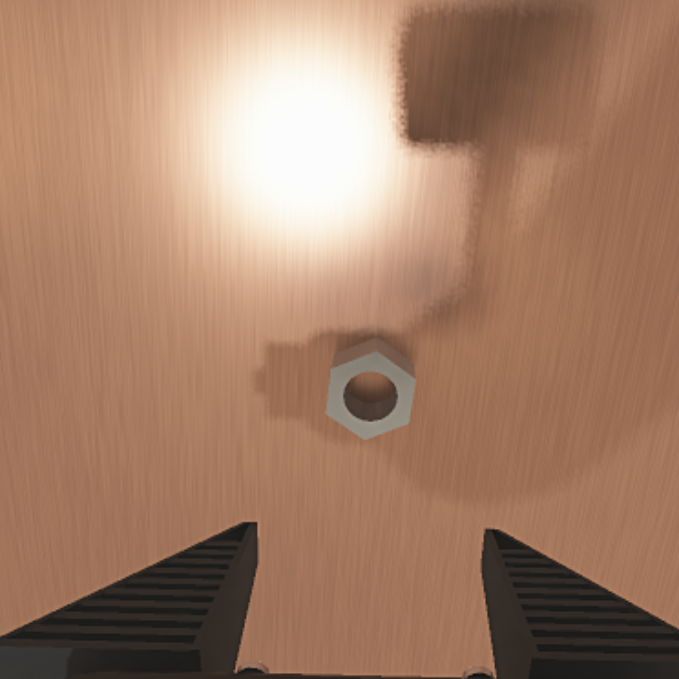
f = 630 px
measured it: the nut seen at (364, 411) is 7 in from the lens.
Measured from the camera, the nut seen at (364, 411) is 7 in away.
